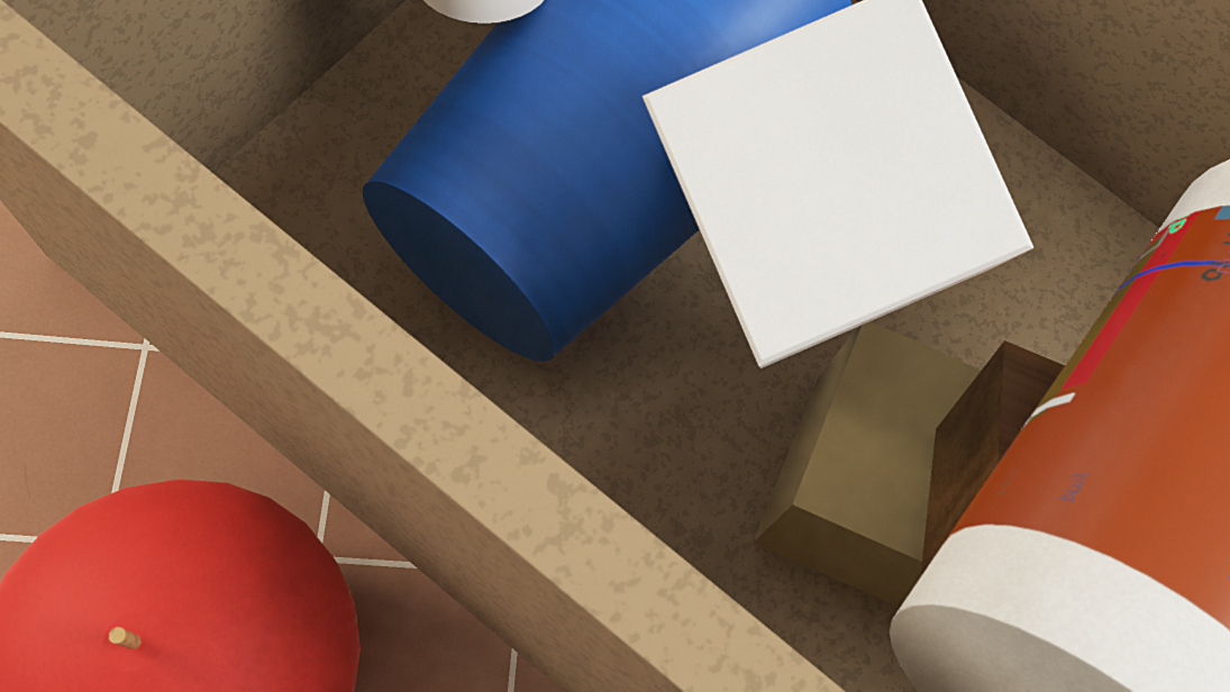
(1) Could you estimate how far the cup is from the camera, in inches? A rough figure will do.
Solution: 10
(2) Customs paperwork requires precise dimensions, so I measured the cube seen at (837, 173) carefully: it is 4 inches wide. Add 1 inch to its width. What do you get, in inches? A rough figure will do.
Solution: 5
